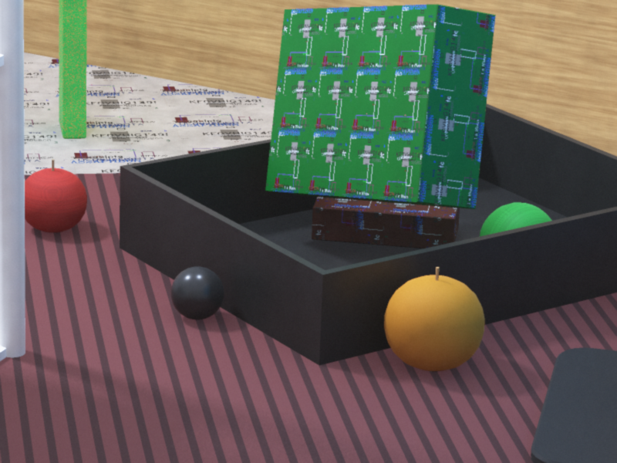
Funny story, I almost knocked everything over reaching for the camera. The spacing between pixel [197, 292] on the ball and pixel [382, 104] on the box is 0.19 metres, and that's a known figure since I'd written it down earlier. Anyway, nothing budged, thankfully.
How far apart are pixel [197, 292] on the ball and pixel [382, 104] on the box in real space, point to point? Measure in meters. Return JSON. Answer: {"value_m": 0.19}
